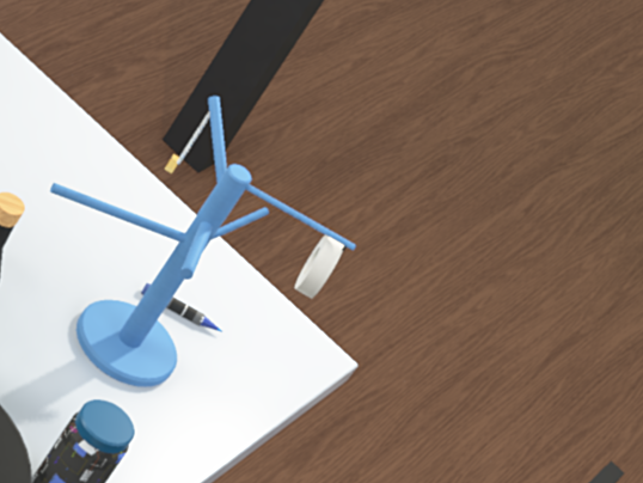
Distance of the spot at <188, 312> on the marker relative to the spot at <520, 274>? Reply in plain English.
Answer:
Between the spot at <188, 312> on the marker and the spot at <520, 274>, the distance is 193 centimetres.
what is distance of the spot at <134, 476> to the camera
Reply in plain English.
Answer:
The spot at <134, 476> has a depth from the camera of 251 centimetres.
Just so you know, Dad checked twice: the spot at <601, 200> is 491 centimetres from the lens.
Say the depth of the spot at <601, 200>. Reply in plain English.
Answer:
The distance from the camera to the spot at <601, 200> is 491 centimetres.
